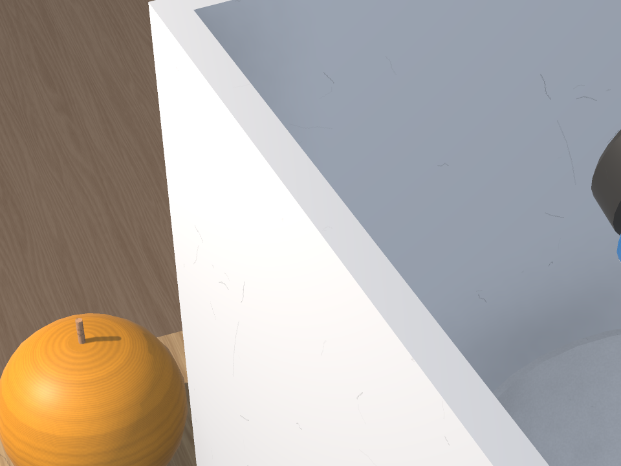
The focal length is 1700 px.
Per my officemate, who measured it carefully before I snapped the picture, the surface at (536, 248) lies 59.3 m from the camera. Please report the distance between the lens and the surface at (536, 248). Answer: About 59.3 centimetres, going by the photo. Is 59.3 m a typo?
